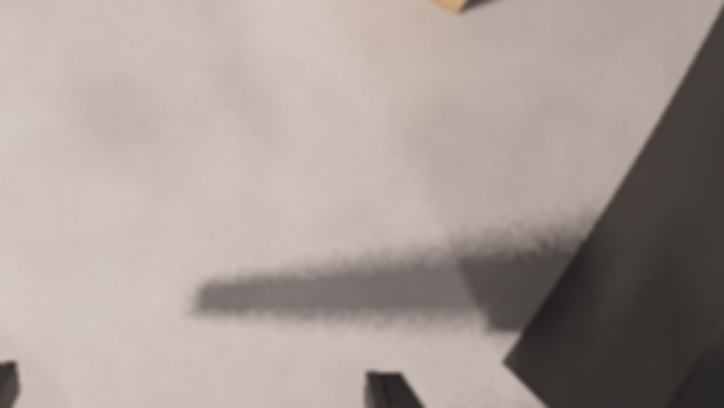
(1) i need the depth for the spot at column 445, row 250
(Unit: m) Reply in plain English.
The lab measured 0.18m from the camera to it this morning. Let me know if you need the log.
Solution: 0.18m, going by the figure you gave.
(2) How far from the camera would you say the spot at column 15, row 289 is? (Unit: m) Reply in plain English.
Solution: It's 0.177m away.
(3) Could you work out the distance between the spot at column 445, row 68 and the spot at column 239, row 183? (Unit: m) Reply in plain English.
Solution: It comes to 0.052m.
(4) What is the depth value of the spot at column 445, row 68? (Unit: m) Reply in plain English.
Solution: That's 0.18m.
